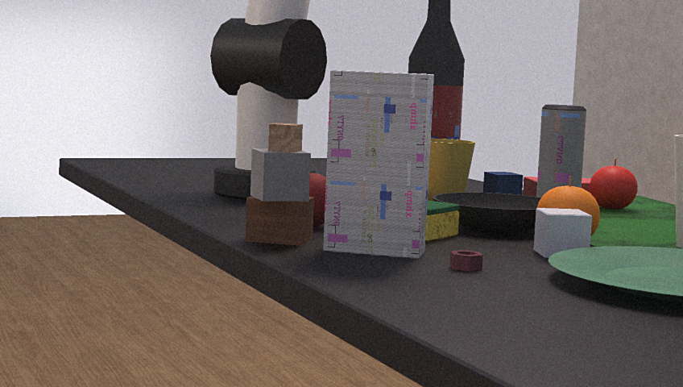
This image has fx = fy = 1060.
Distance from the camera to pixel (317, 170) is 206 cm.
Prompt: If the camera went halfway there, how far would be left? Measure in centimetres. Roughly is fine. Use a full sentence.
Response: Going by the figure you gave, it's 103 cm.

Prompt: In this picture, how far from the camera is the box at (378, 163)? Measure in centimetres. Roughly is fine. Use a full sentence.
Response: In camera coordinates, the box at (378, 163) has a depth of 115 cm.

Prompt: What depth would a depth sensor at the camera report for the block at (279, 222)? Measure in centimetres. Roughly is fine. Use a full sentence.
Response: The camera sees the block at (279, 222) at a depth of 121 cm.

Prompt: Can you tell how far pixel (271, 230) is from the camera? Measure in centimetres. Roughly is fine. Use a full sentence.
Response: Pixel (271, 230) has a depth from the camera of 121 cm.

